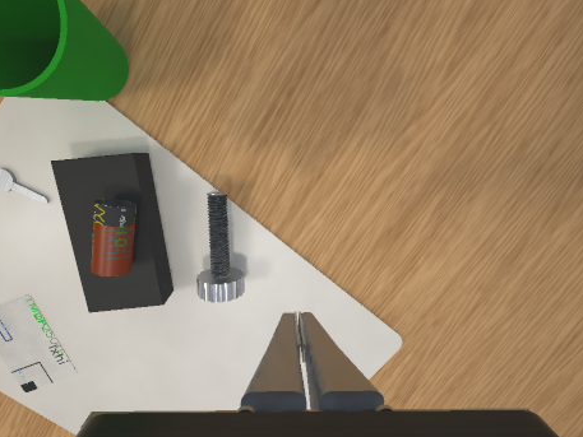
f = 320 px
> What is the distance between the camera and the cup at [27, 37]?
Around 7.9 inches.
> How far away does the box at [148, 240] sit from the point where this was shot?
Around 9.3 inches.
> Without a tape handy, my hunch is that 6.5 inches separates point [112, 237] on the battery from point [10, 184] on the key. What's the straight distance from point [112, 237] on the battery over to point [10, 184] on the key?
Around 4.5 inches.
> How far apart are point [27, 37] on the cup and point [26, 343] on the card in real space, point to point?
Around 9.9 inches.
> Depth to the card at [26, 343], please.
Around 10.9 inches.
